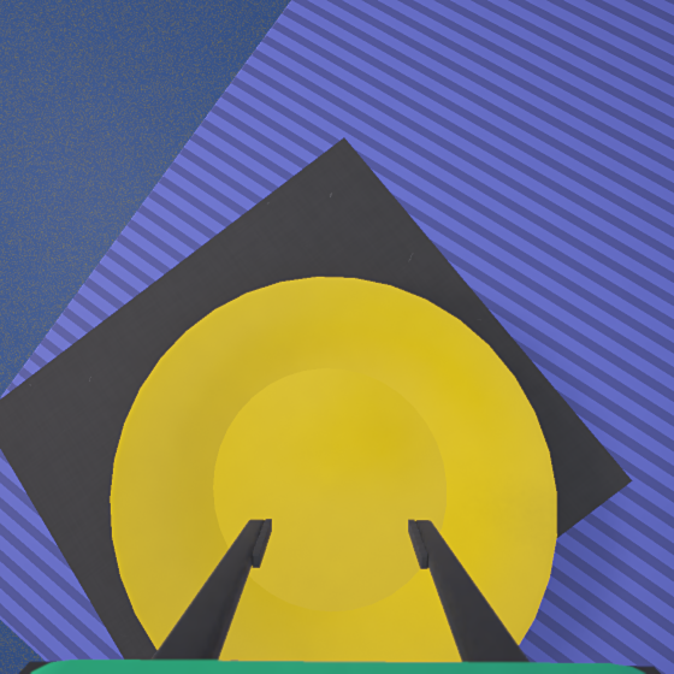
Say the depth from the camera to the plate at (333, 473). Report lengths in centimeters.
19.2
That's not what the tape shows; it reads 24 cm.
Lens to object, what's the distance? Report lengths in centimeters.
24
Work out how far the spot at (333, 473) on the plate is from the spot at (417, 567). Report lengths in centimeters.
7.4
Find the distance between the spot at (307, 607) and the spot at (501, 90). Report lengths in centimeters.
36.4
